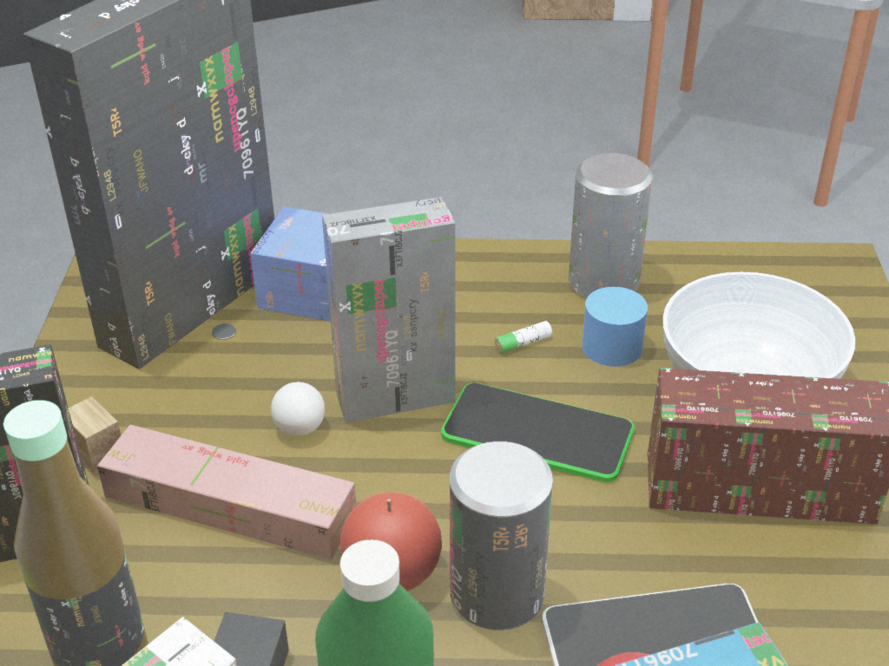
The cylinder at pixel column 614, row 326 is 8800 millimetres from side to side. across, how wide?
I think there's been a mix-up: it looks like 50 millimetres, not 8800 millimetres.
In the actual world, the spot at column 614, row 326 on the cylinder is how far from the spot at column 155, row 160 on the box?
~395 millimetres
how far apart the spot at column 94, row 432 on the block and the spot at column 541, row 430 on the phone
~345 millimetres
